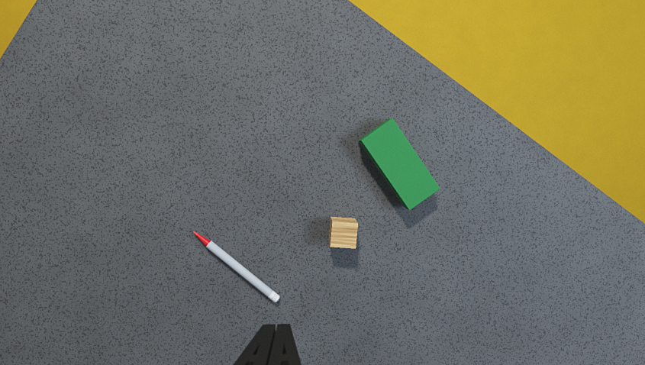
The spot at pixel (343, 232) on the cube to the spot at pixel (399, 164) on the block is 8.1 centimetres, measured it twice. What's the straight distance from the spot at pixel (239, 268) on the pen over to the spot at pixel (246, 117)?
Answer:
Approximately 14.4 centimetres.
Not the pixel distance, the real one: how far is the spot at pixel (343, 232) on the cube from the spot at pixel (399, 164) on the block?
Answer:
8.1 centimetres.
